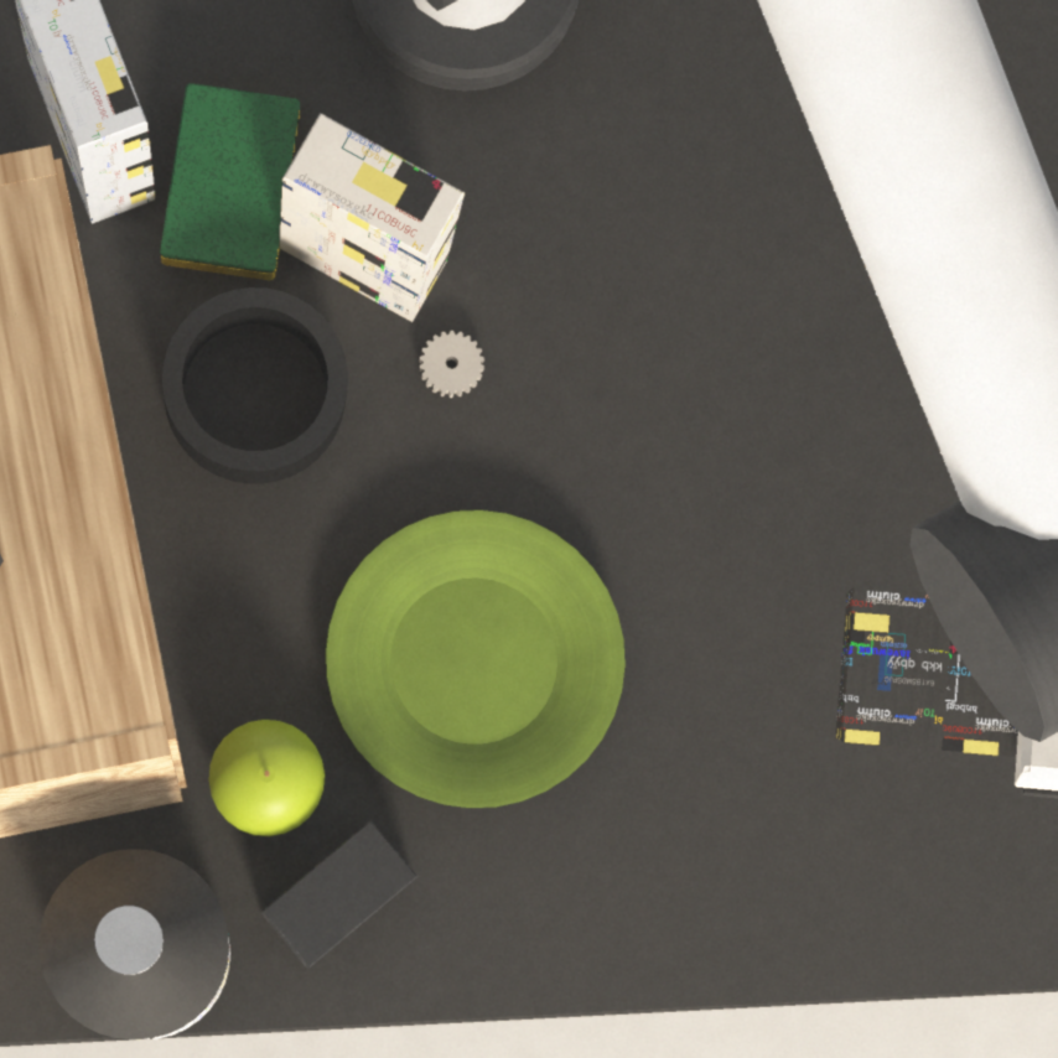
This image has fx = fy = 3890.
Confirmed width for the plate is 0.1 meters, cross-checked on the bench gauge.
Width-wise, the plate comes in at 0.1 meters.
